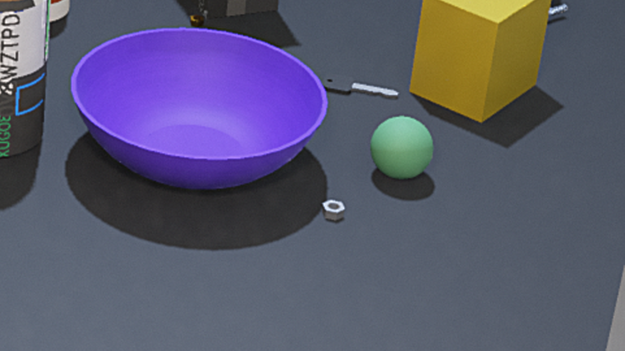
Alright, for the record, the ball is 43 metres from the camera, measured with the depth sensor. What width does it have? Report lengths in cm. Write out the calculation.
43 metres can't be right, so I'll go by the picture.
Distance: about 146.9 cm
Edges: (370, 148), (433, 148)
Size in pixels = 433 - 370 = 63 px
Focal length: about 2160 px
Real size = distance * size in pixels / focal length = 146.9 * 63 / 2160 = 4.3 cm
